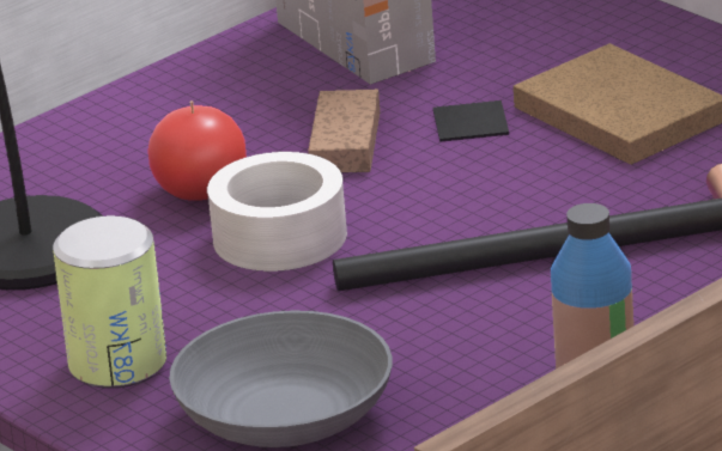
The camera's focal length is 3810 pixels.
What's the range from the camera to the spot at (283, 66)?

10.7 feet

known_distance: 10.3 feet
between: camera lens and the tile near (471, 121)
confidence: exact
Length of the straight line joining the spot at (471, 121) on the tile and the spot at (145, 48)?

1.6 feet

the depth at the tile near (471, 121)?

10.3 feet

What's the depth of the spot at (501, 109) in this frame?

10.3 feet

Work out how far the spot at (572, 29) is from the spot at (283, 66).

0.8 feet

